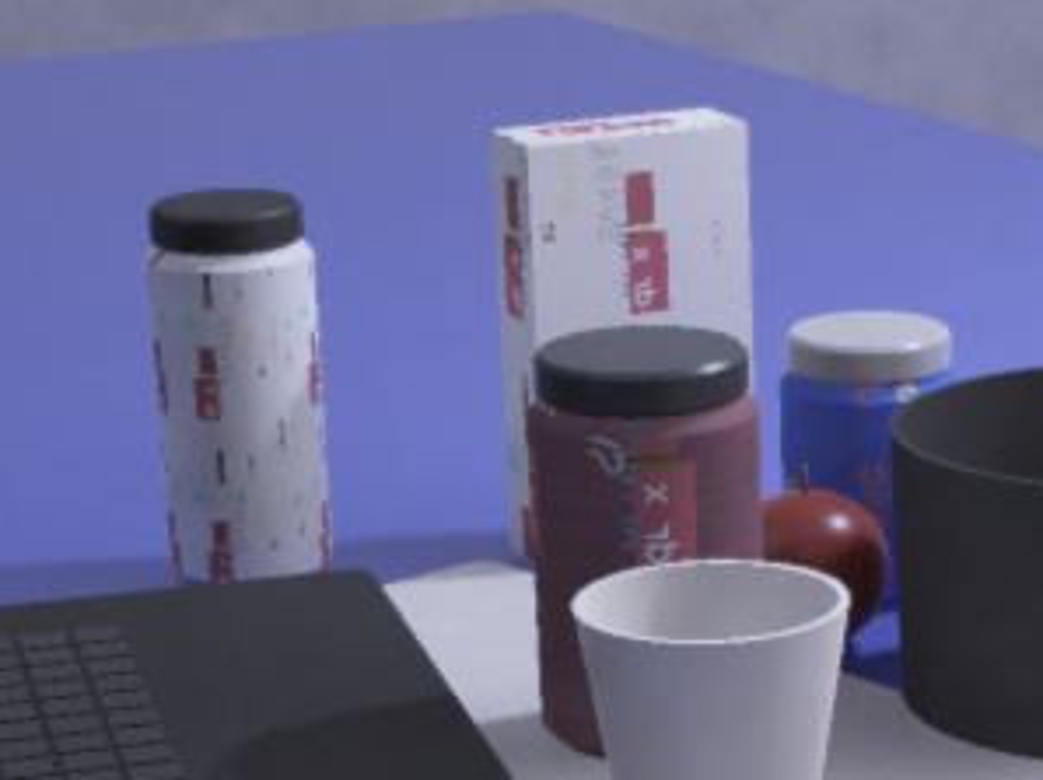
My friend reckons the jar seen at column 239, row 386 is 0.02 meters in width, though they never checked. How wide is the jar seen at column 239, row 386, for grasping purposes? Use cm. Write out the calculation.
Depth ≈ 138.0 cm
Edges: (159, 390), (319, 377)
Size in pixels = √((319 - 159)² + (390 - 377)²) = 161 px
Focal length ≈ 3690 px
Physical size = depth × size in pixels / focal length = 138.0 × 161 / 3690 = 6.0 cm
